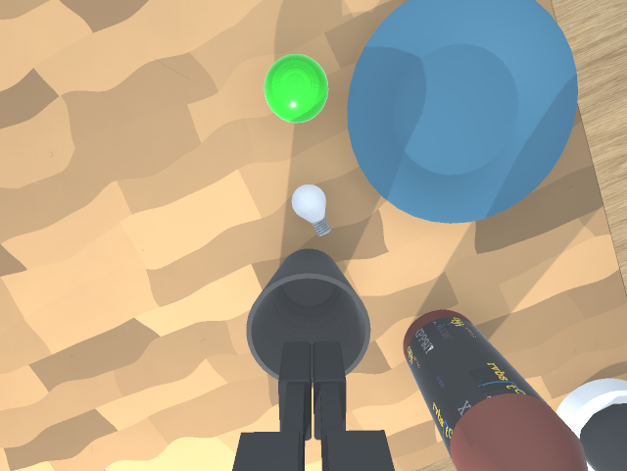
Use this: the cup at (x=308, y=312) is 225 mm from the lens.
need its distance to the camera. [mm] 225 mm.
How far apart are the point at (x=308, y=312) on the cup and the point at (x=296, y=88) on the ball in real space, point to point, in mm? About 127 mm.
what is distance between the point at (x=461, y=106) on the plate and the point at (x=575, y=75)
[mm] About 58 mm.
